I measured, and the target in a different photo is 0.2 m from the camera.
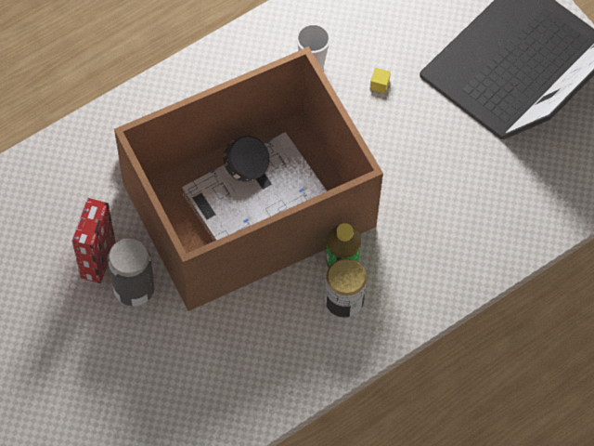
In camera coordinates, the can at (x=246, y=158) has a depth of 3.23 m.
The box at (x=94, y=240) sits 3.06 m from the camera.
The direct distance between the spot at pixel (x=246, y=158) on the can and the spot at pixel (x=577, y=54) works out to 0.72 m.
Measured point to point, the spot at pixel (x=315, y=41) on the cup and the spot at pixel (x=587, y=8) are 1.14 m apart.
